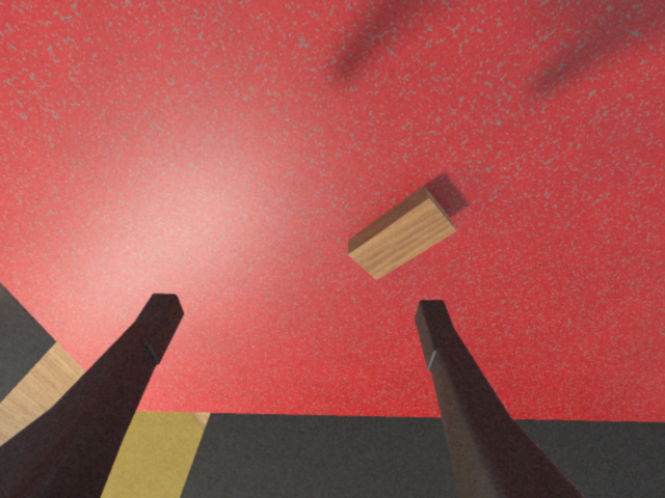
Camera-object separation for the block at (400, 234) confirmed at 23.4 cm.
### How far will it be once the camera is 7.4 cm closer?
16 cm

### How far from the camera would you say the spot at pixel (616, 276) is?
27.2 cm

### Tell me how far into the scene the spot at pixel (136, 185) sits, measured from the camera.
24.3 cm

